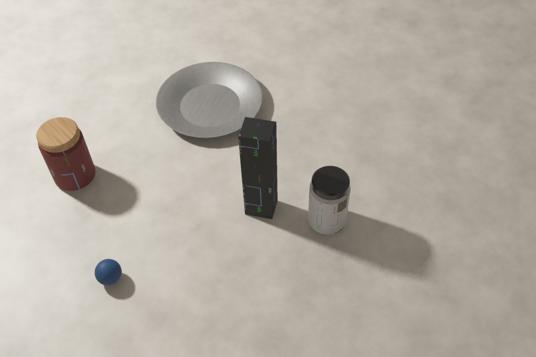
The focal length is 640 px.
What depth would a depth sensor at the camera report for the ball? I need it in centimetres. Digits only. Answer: 92.9
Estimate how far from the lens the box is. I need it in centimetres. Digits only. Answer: 92.2
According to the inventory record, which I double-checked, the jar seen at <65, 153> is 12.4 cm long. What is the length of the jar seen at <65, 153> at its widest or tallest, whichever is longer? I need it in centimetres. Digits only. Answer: 12.4
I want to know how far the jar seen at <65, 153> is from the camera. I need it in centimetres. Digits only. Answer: 99
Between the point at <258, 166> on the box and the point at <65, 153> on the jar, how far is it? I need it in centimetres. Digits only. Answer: 30.8
